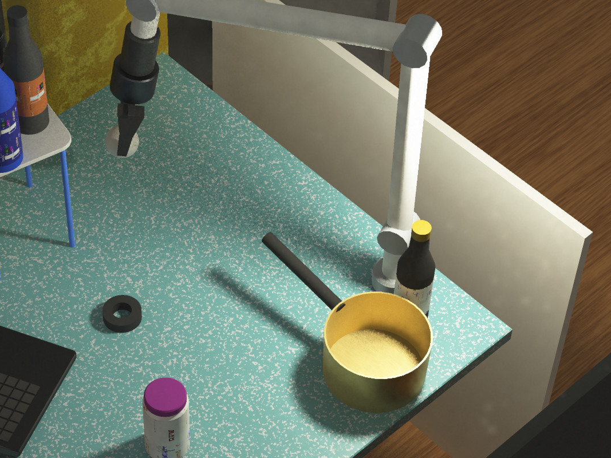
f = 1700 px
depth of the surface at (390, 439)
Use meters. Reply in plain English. 3.48m or so.
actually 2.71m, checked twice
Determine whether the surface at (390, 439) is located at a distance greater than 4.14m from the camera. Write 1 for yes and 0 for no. 0
